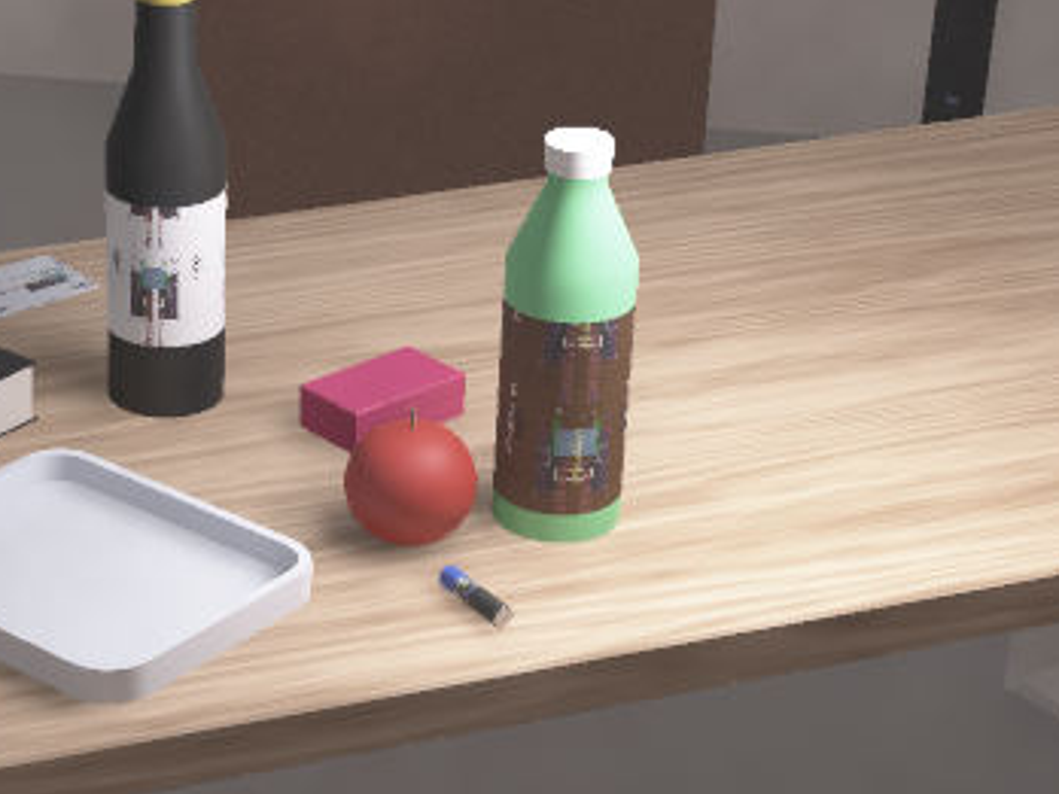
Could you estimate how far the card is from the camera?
About 172 cm.
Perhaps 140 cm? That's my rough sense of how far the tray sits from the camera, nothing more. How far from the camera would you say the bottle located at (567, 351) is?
About 141 cm.
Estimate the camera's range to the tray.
About 143 cm.
